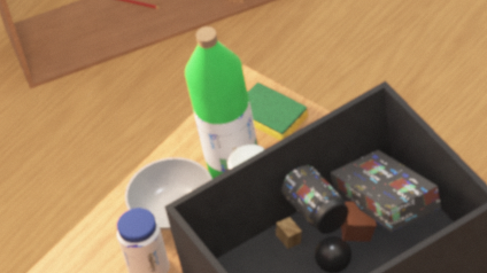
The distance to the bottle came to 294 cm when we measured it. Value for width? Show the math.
Depth = 294.0 cm, as given
Endpoints: (193, 106), (247, 93)
Size in pixels = sqrt((247 - 193)^2 + (106 - 93)^2) = 56 px
Focal length ≈ 1920 px
Actual size = depth * size in pixels / focal length = 294.0 * 56 / 1920 = 8.6 cm
